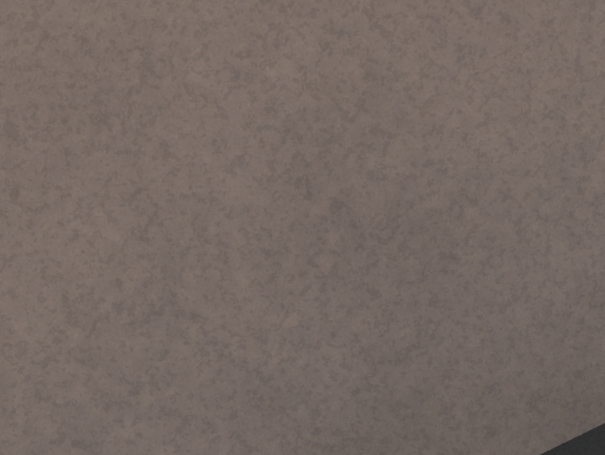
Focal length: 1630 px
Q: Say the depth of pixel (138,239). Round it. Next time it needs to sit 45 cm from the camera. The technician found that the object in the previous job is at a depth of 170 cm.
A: 32 cm.
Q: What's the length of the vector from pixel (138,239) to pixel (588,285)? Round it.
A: 10 cm.
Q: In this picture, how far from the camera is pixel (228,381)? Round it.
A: 33 cm.
